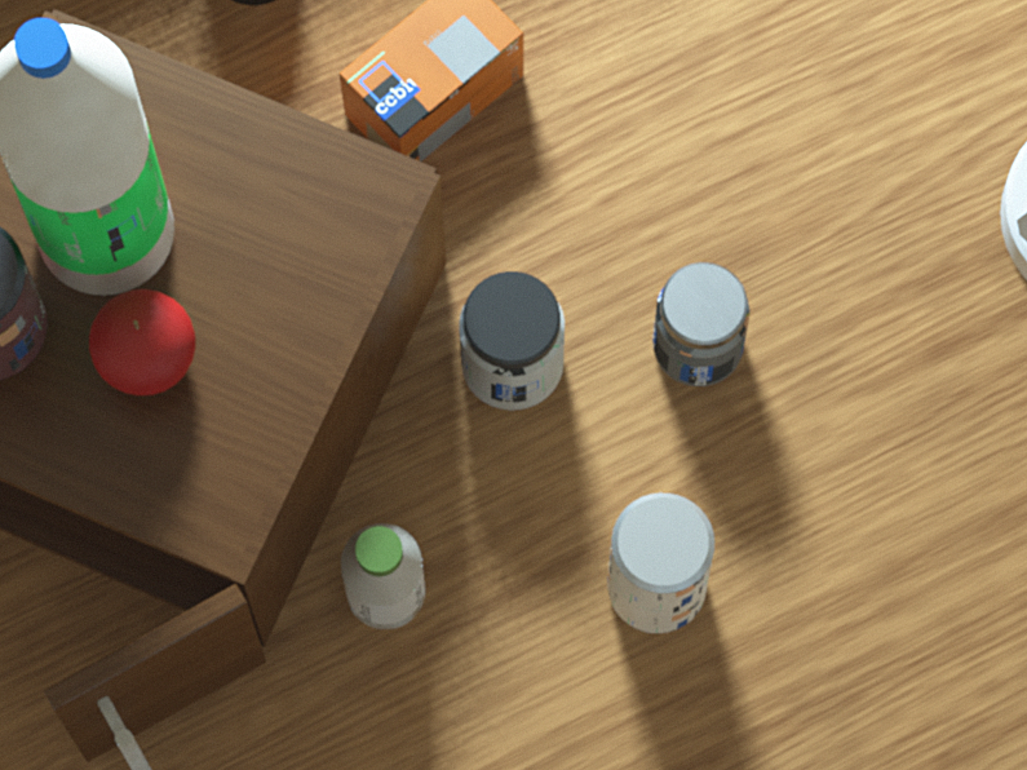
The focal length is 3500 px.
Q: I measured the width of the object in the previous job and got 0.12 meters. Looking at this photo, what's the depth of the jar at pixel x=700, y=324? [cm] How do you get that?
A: Real size ≈ 6.0 cm
Edges: (656, 319), (746, 329)
Size in the image = √((746 − 656)² + (329 − 319)²) = 91 px
Depth = focal length × real size / size in the image = 3500 × 6.0 / 91 = 230.8 cm
